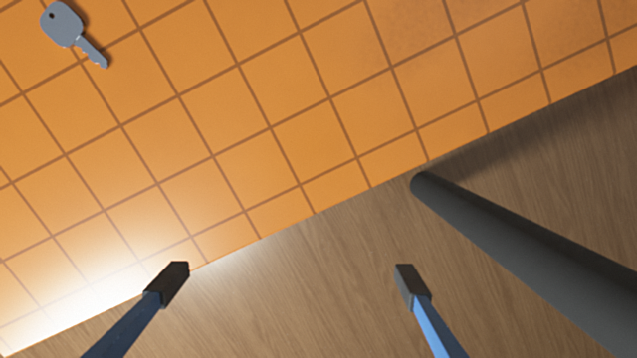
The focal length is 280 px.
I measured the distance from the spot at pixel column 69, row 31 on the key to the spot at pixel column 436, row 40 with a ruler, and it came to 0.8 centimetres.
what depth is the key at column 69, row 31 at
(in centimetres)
Approximately 20.5 centimetres
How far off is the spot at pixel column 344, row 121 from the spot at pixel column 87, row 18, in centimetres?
Approximately 20.4 centimetres
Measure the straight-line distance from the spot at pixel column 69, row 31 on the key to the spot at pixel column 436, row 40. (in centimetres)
Roughly 27 centimetres. The 0.8 centimetres figure must have the wrong number or unit.
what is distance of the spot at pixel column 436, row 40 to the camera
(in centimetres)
Approximately 21.5 centimetres
